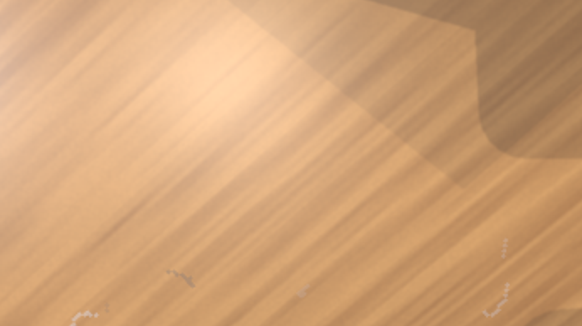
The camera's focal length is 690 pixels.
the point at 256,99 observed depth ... 9.8 cm
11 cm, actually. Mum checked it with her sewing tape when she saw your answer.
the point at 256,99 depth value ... 11 cm
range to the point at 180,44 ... 10.7 cm
